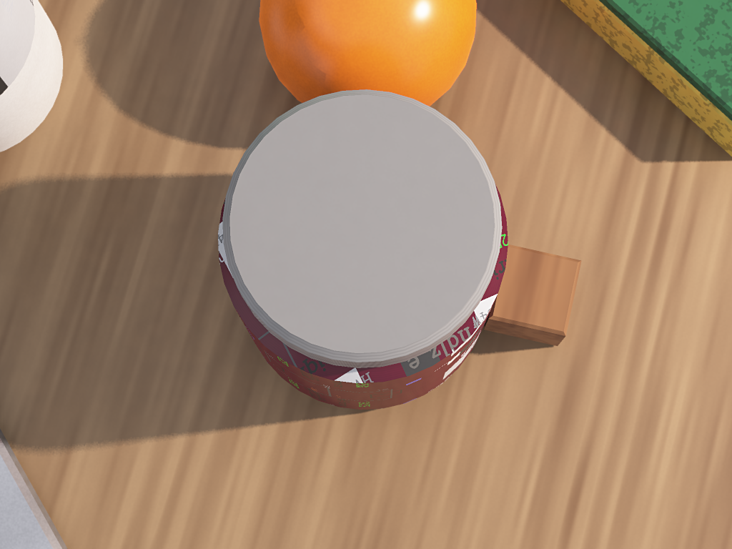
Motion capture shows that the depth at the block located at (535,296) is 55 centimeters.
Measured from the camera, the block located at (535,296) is 55 centimeters away.
